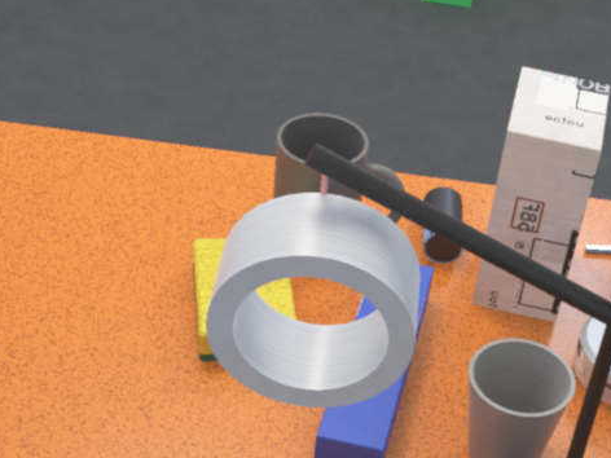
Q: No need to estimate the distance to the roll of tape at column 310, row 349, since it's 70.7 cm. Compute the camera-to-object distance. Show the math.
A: Depth = 70.7 cm (from the question)
Answer: 70.7 cm
